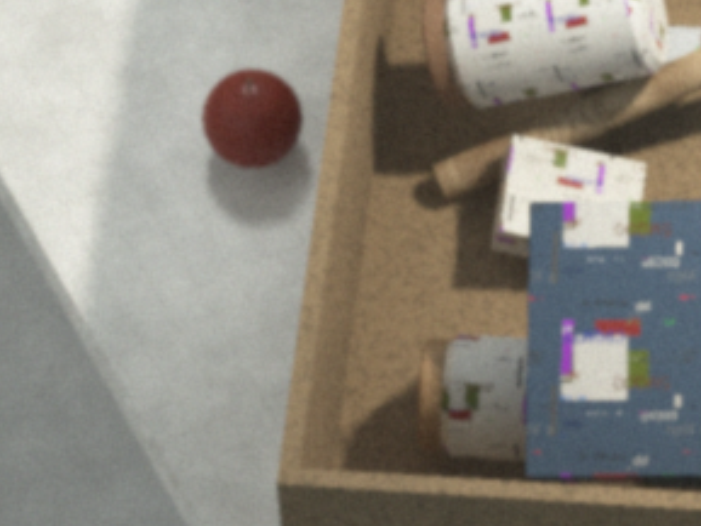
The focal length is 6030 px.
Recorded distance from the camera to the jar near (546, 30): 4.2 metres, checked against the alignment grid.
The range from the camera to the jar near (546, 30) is 4.2 metres.
